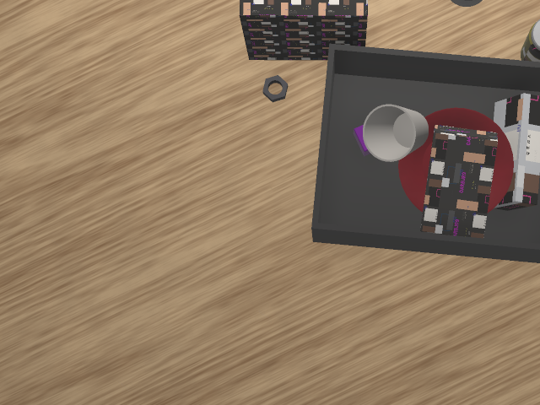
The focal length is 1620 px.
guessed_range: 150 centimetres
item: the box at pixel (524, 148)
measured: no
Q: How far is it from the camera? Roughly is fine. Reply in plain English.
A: It's roughly 263 centimetres from the lens.
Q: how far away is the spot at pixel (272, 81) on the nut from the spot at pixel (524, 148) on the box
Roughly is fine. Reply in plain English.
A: Roughly 44 centimetres.
